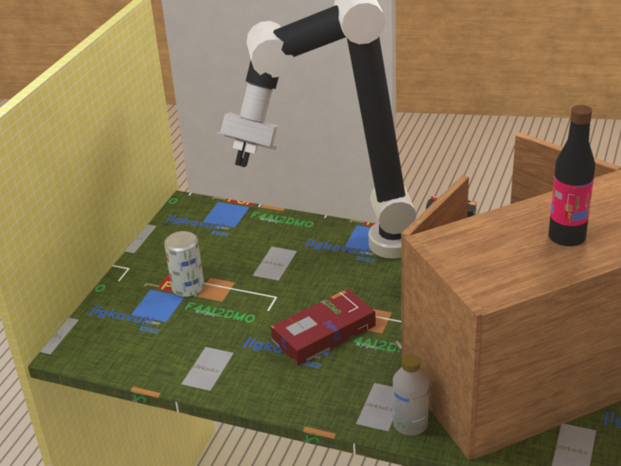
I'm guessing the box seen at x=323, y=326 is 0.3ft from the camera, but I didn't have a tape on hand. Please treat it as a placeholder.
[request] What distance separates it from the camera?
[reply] About 6.3ft.
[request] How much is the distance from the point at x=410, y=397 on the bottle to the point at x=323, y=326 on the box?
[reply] About 1ft.
